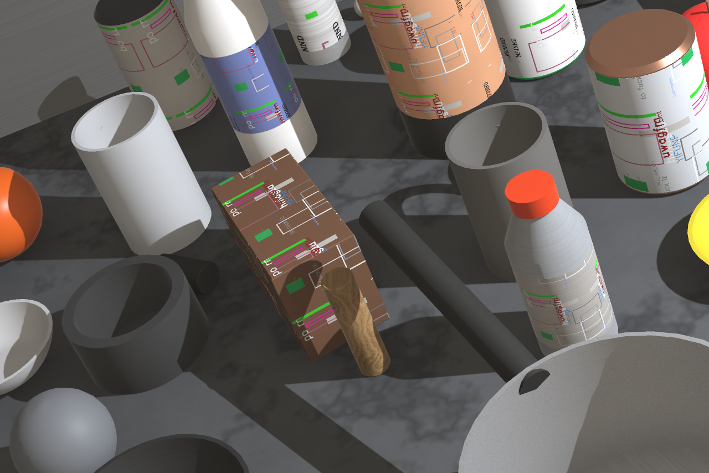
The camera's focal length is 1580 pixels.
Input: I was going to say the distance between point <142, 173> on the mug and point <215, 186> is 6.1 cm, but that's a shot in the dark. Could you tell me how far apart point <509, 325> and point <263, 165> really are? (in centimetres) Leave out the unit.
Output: 22
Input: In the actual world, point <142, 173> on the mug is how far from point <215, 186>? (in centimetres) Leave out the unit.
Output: 7.7
